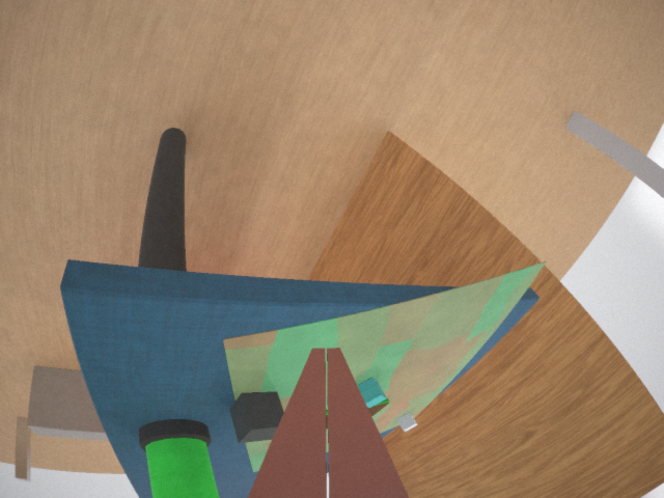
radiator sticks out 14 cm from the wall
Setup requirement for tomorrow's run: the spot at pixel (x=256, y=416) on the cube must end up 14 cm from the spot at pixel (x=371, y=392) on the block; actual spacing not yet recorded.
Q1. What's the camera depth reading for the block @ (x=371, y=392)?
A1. Approximately 37.5 cm.

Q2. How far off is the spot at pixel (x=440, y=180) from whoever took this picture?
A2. Approximately 98.3 cm.

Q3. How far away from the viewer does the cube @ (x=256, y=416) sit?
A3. Approximately 27.9 cm.

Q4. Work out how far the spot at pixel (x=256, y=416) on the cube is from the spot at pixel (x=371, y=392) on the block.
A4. Approximately 15.8 cm.

